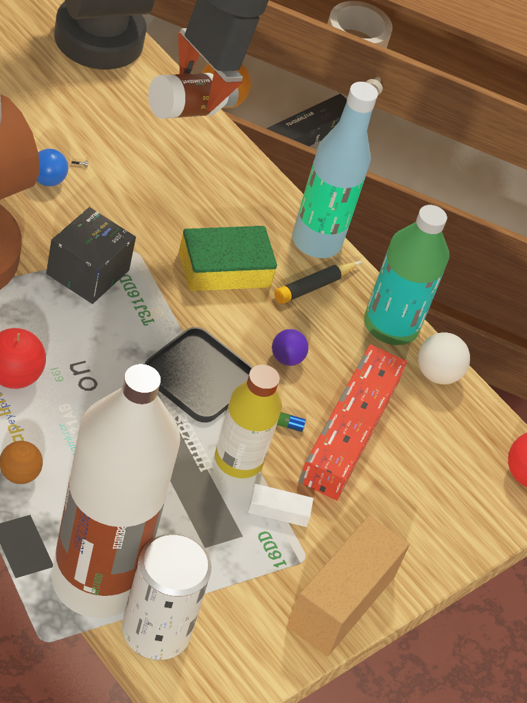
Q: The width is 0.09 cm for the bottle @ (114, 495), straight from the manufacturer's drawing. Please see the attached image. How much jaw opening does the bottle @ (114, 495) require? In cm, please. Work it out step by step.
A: 0.09 cm can't be right, so I'll go by the picture.
Distance from the camera ≈ 157.6 cm
Opposite edges: (69, 478), (163, 503)
Size in the image = √((163 - 69)² + (503 - 478)²) = 97 px
Focal length ≈ 1780 px
Real size = distance from the camera · size in the image / focal length = 157.6 · 97 / 1780 = 8.6 cm
